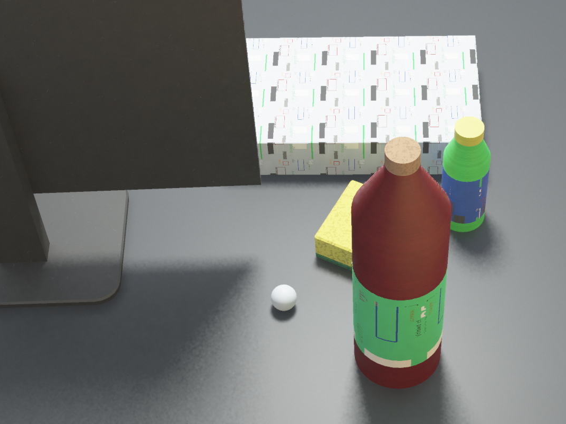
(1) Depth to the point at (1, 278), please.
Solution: 136.6 cm.
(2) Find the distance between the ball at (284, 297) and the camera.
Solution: 131.2 cm.
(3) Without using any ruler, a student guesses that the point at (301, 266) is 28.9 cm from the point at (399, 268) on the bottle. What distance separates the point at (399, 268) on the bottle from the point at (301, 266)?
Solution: 27.3 cm.
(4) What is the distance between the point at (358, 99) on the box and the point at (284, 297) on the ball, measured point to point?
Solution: 26.6 cm.
